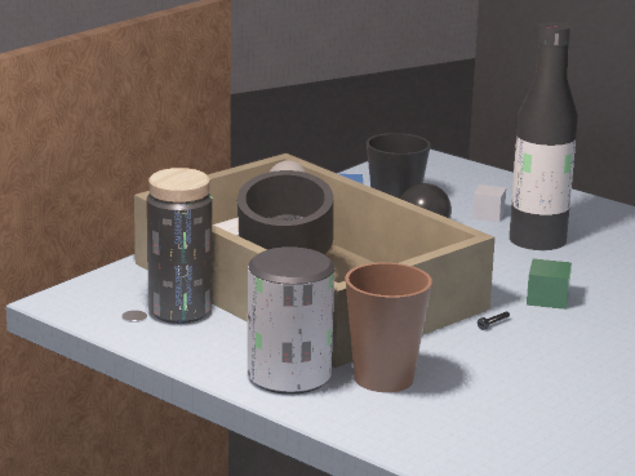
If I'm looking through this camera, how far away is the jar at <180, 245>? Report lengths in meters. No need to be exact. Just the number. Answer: 1.6
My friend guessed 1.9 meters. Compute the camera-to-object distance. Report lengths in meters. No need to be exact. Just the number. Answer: 1.6
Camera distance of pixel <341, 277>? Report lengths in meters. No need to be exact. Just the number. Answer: 1.7
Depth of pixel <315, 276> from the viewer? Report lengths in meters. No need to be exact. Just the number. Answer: 1.4
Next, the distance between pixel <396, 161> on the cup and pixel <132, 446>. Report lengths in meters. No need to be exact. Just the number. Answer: 0.7
